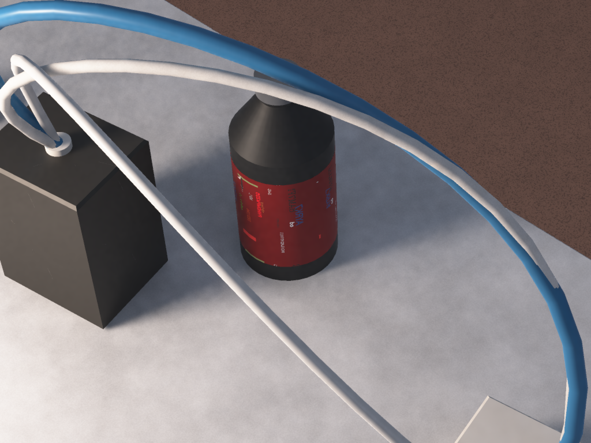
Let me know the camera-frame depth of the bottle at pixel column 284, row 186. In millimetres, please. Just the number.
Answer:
943
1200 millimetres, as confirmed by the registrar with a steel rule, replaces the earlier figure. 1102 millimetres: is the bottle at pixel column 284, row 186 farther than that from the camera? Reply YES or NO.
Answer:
YES
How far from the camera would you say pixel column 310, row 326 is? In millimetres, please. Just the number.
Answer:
1255
